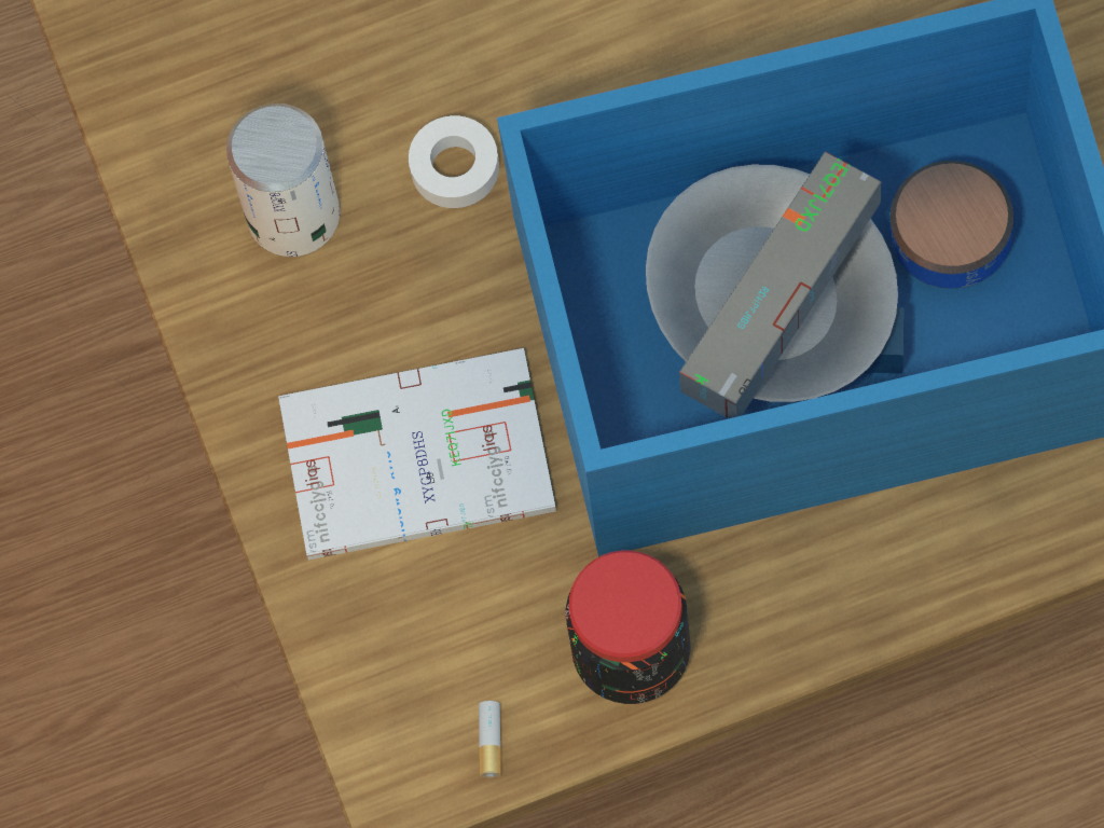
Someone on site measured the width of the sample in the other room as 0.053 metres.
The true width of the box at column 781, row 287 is 0.05 metres.
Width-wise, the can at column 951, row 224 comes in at 0.08 metres.
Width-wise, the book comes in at 0.12 metres.
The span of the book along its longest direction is 0.17 metres.
